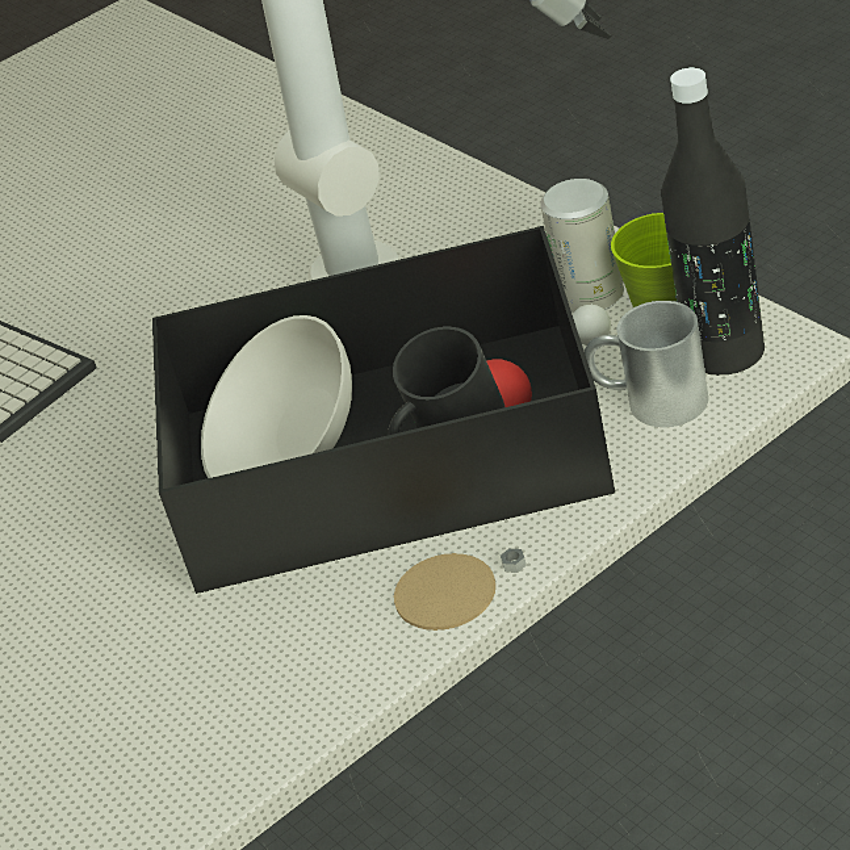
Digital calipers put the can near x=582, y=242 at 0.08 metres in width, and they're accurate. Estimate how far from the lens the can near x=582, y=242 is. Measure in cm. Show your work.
Actual size = 8.0 cm (as stated)
Edge pixels: (552, 251), (611, 239)
Size in the image = √((611 - 552)² + (251 - 239)²) = 60 px
Focal length ≈ 2050 px
Distance from the camera = focal length · actual size / size in the image = 2050 · 8.0 / 60 = 273.3 cm
